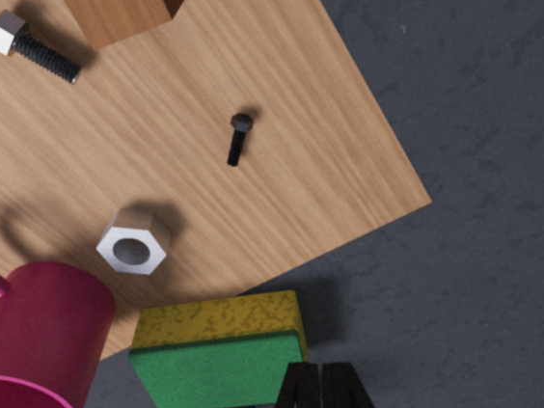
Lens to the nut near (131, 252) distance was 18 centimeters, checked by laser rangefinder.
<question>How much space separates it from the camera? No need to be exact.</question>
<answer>18 centimeters</answer>
